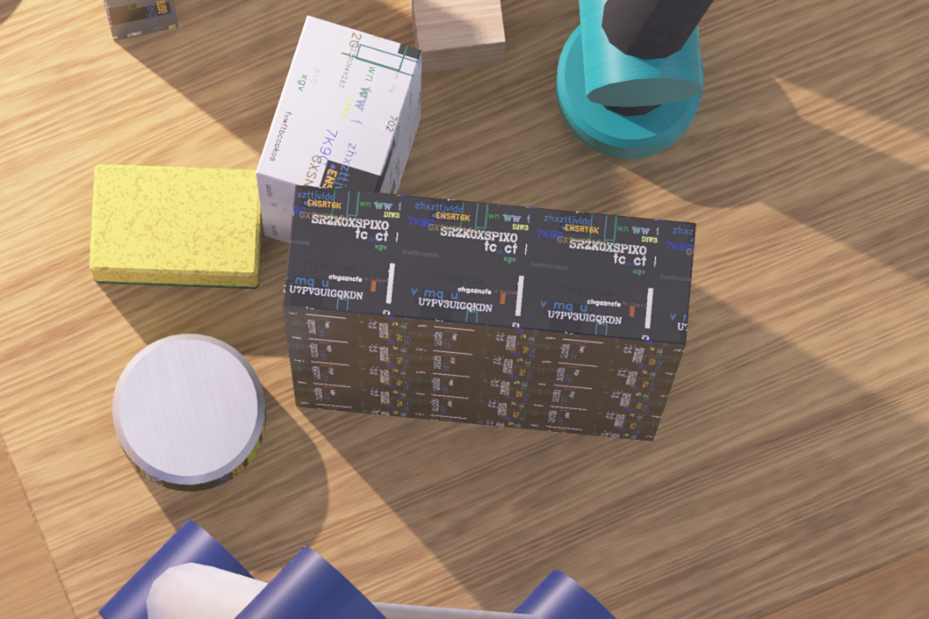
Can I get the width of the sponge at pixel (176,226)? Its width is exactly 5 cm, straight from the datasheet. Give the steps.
Actual size ≈ 5.0 cm (your figure)
So the width is 5.0 cm.
